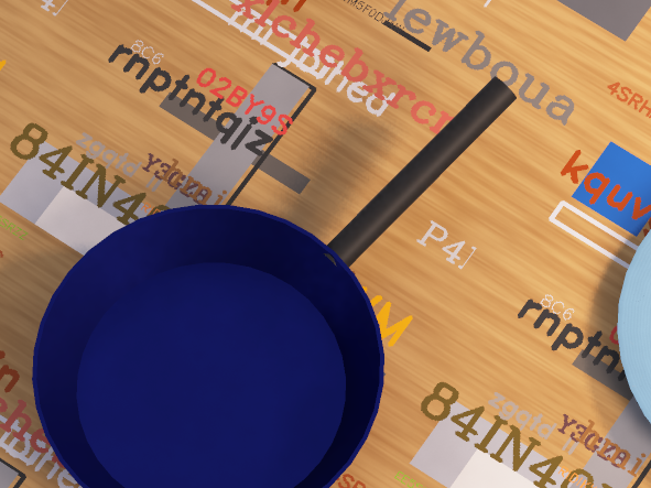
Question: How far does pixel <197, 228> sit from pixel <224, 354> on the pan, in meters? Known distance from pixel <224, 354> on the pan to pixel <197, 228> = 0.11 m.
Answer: 0.11 m

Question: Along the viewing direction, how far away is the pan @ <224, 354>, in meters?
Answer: 3.45 m

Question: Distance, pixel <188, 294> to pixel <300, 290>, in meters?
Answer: 0.1 m

